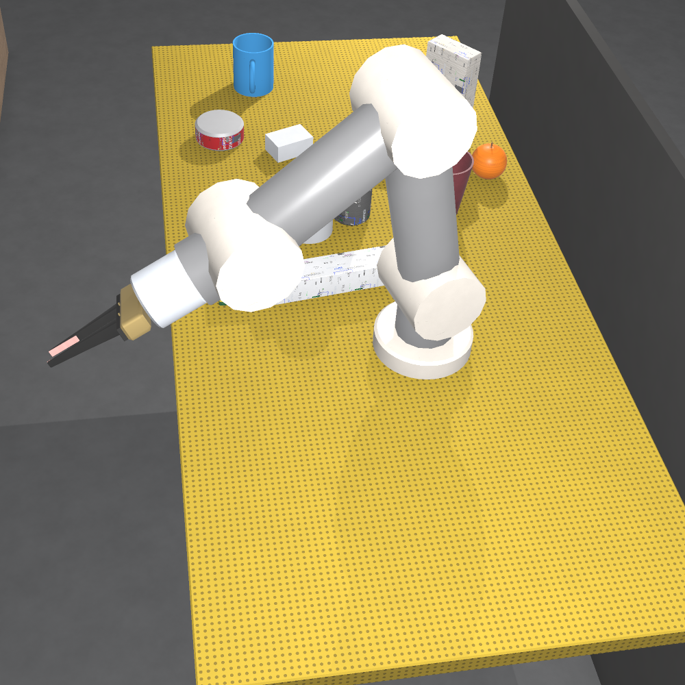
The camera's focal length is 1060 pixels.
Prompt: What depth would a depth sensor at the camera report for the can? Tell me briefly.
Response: The z-distance from the camera to the can is 1.82 metres.

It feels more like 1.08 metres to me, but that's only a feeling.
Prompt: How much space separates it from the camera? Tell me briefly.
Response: The can sits 1.82 metres from the camera.

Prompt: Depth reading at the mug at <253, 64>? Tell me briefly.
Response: In camera coordinates, the mug at <253, 64> has a depth of 1.9 metres.

